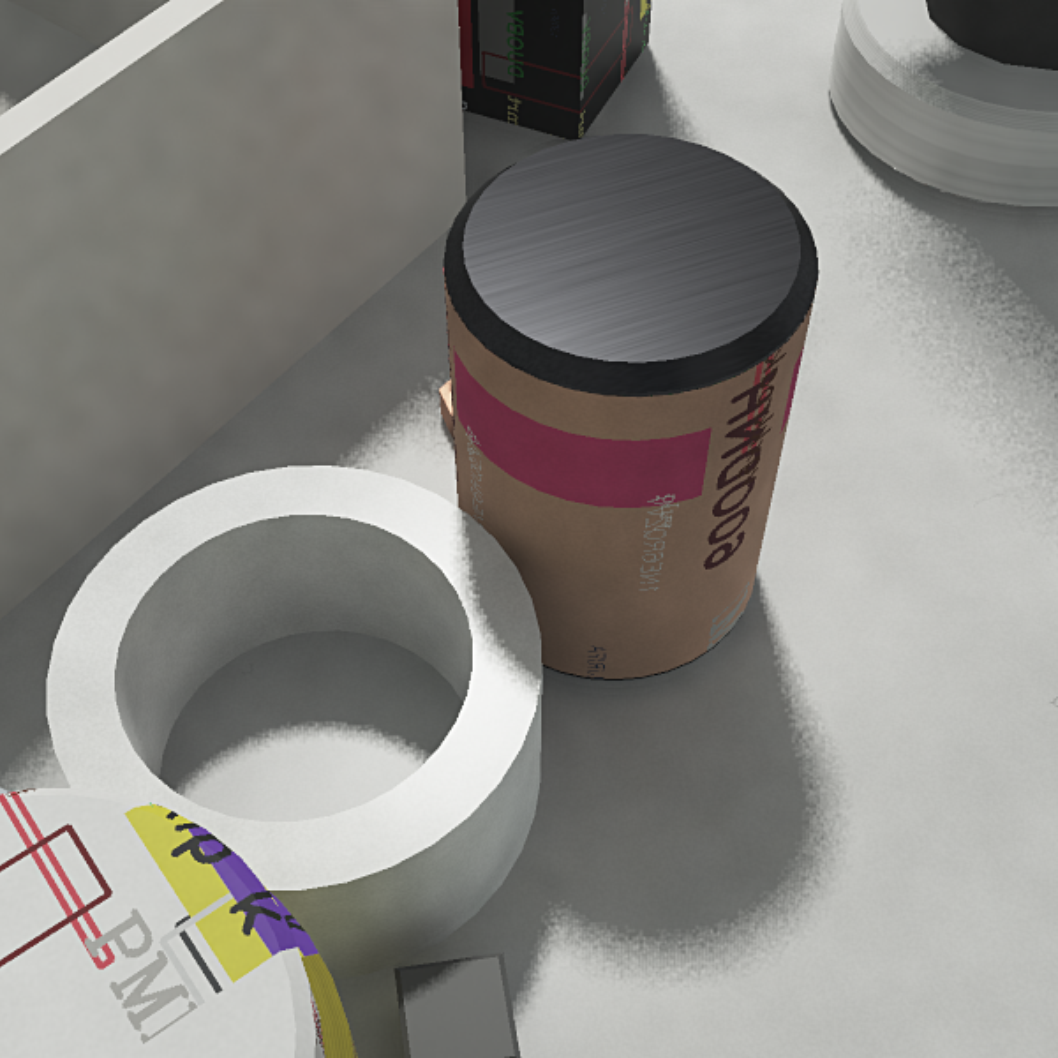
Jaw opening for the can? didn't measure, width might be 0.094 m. Approx. 0.071 m
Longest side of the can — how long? Approx. 0.124 m
